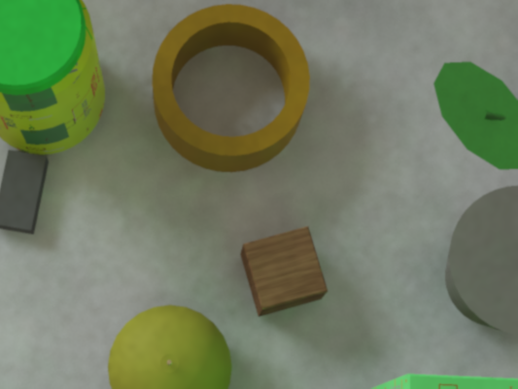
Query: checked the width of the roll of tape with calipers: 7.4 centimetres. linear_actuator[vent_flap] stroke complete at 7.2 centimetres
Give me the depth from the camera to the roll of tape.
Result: 64 centimetres.
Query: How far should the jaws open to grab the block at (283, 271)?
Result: 3.4 centimetres wide.
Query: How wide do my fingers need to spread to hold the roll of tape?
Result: From what you told me, 7.4 centimetres.
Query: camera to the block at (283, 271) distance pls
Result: The camera is 60 centimetres from the block at (283, 271).
